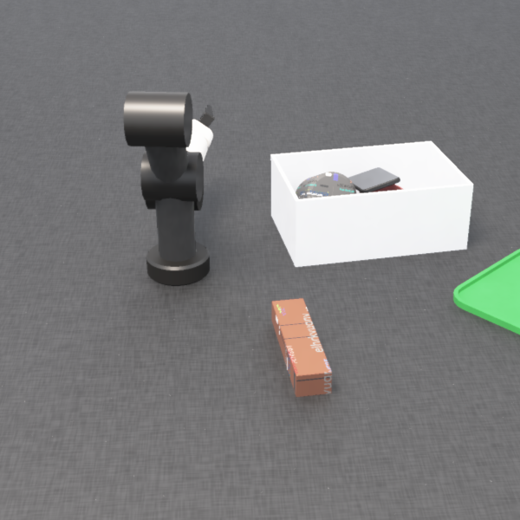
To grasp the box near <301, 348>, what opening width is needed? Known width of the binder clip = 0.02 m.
0.05 m.
